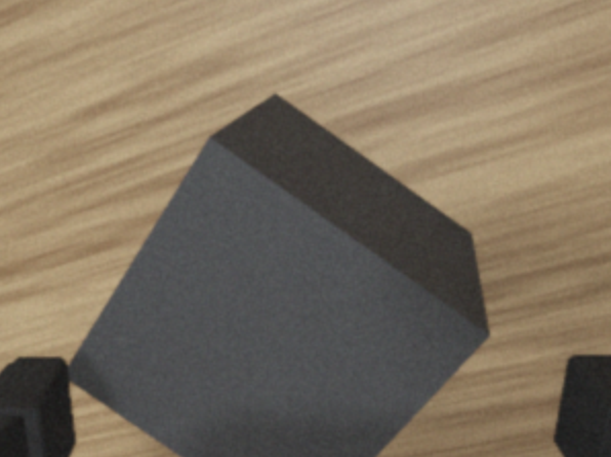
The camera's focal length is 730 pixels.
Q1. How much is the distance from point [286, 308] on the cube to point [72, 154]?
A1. approximately 9.4 cm

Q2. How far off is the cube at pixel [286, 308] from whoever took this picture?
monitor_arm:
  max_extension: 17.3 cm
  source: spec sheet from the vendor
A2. approximately 13.5 cm

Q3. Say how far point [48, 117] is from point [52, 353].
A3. approximately 7.2 cm

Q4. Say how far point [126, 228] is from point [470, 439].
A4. approximately 11.3 cm

